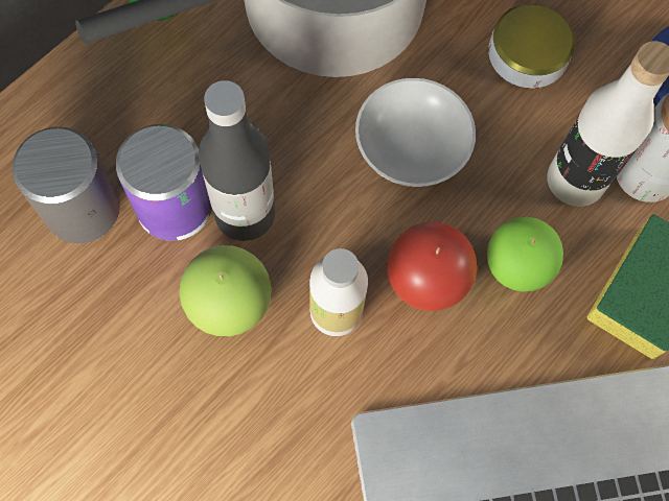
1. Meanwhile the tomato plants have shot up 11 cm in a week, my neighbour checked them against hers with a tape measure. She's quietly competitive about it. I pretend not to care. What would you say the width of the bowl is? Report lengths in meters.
Something like 0.118 meters.
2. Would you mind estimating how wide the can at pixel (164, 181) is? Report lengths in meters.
Approximately 0.068 meters.
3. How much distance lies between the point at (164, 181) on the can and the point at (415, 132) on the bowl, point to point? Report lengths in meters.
That's roughly 0.276 meters.
